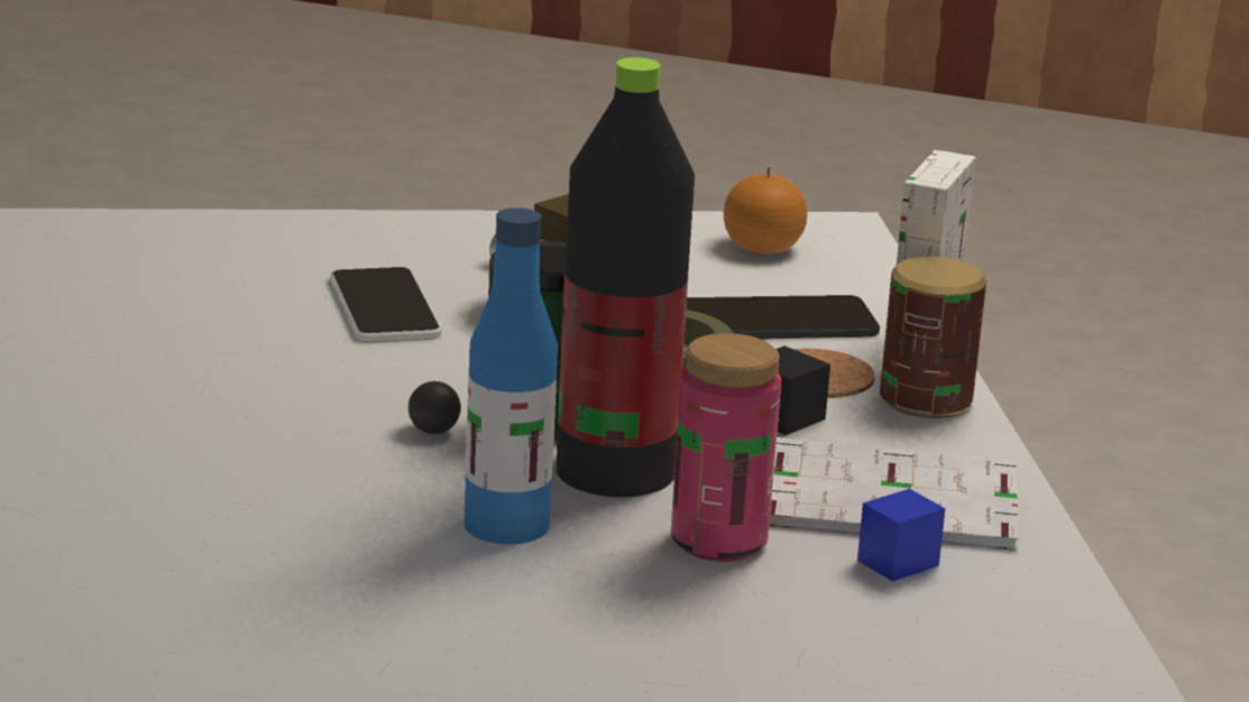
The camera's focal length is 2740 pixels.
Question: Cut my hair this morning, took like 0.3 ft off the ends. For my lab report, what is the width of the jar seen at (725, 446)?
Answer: Approx. 0.2 ft

